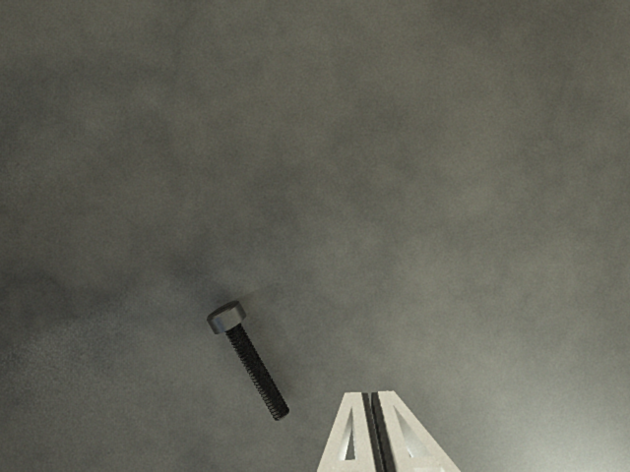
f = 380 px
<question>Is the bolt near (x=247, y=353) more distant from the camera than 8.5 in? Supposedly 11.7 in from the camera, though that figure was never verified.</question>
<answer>nope</answer>
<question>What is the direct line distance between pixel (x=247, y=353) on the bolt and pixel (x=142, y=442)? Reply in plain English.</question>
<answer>Going straight from pixel (x=247, y=353) on the bolt to pixel (x=142, y=442) covers 2.9 in.</answer>
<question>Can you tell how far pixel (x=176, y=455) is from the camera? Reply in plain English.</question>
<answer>In camera coordinates, pixel (x=176, y=455) has a depth of 7.3 in.</answer>
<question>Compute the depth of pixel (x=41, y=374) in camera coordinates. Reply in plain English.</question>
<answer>Pixel (x=41, y=374) has a depth from the camera of 7.1 in.</answer>
